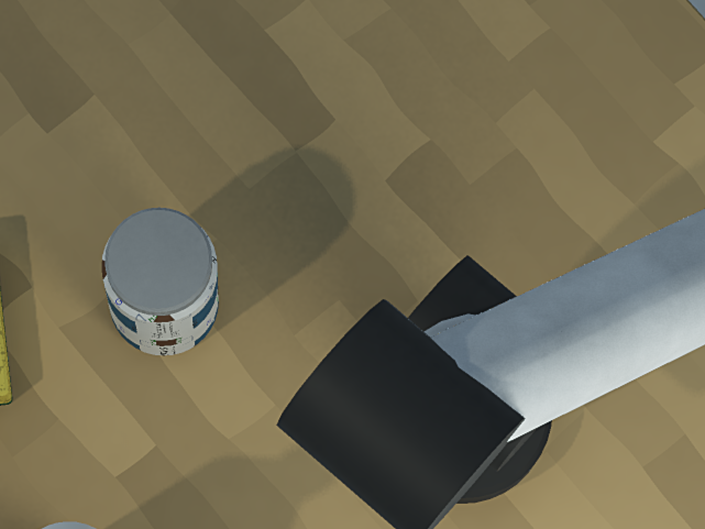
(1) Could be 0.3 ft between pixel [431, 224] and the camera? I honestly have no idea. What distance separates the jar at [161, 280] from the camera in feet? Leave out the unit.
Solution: 5.8
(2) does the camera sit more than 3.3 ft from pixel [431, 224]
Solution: yes
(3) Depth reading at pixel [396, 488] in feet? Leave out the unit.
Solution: 4.8
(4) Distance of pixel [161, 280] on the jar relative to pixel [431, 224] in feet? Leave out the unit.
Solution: 0.8
